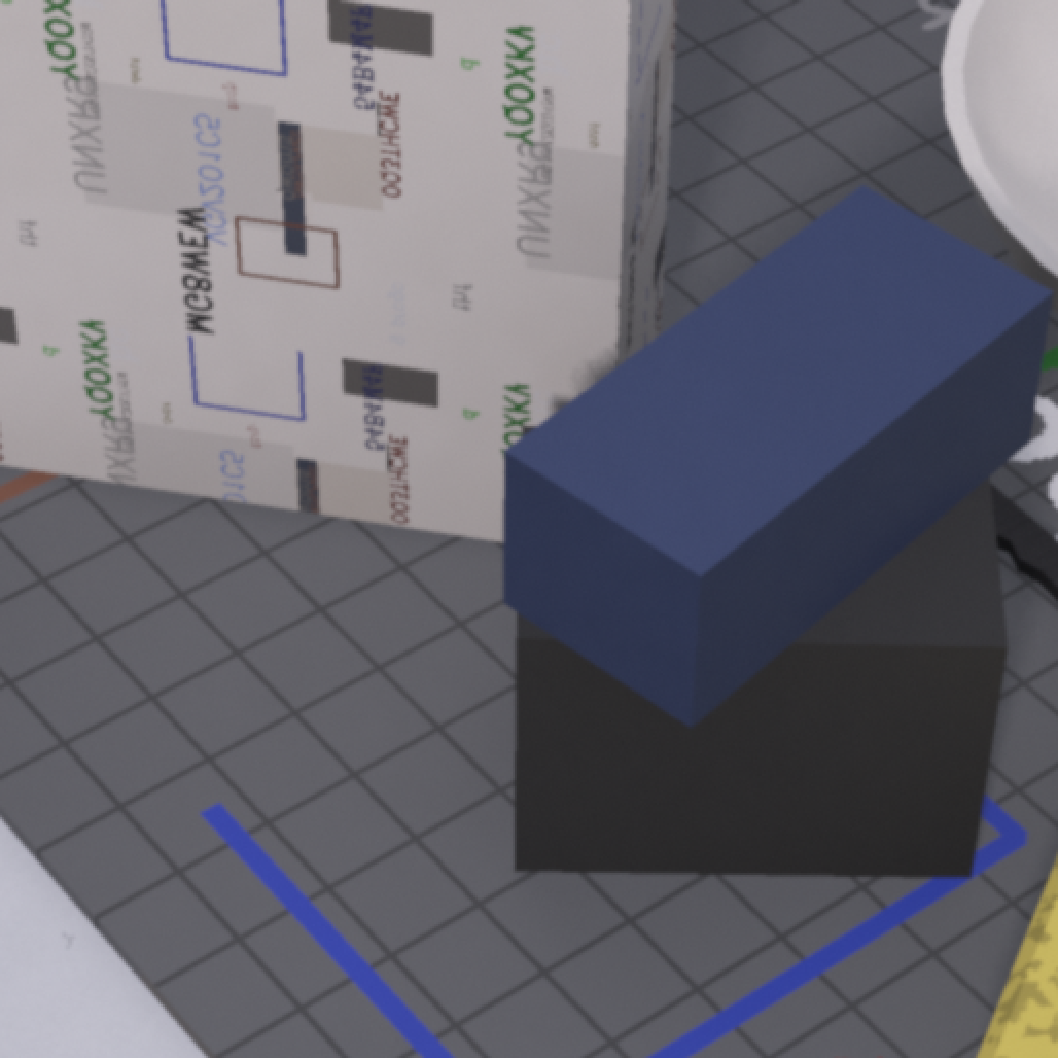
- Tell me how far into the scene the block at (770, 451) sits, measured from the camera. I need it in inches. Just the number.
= 15.3
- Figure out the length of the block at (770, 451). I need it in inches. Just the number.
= 2.8
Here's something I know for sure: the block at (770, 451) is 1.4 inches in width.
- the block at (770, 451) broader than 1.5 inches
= no
